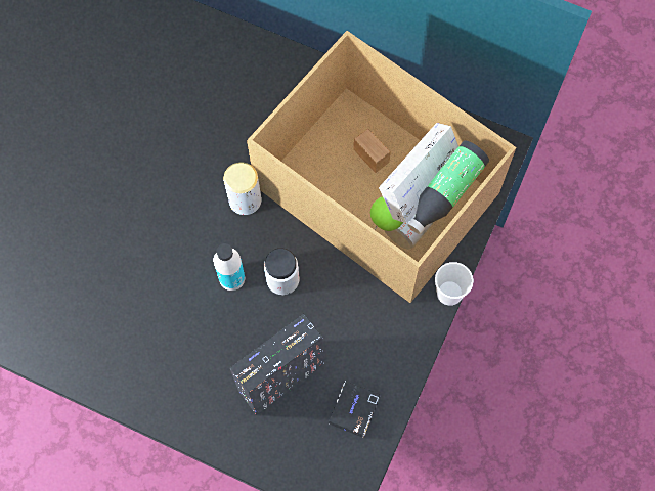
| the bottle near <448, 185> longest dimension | 0.7 feet |
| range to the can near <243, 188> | 6.9 feet |
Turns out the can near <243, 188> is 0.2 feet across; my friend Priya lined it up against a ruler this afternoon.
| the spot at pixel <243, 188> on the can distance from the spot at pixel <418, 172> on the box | 1.1 feet |
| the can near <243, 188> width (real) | 0.2 feet |
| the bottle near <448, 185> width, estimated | 0.2 feet |
